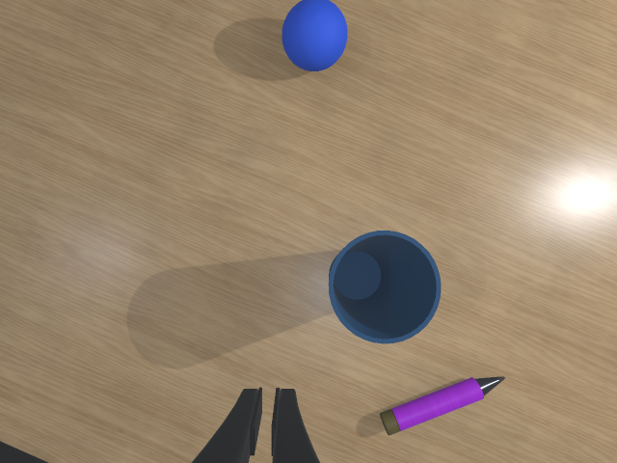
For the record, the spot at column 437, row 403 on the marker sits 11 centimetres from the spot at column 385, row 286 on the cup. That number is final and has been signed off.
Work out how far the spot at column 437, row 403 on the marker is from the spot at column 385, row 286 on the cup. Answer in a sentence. The 3D distance between the spot at column 437, row 403 on the marker and the spot at column 385, row 286 on the cup comes to 11 centimetres.
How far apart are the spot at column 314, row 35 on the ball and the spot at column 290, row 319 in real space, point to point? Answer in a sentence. Between the spot at column 314, row 35 on the ball and the spot at column 290, row 319, the distance is 24.5 centimetres.
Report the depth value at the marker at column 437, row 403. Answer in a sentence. The distance between the lens and the marker at column 437, row 403 is 32.4 centimetres.
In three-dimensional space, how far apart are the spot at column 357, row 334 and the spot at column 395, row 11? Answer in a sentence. Taking depth into account, the spot at column 357, row 334 and the spot at column 395, row 11 are 30.8 centimetres apart.
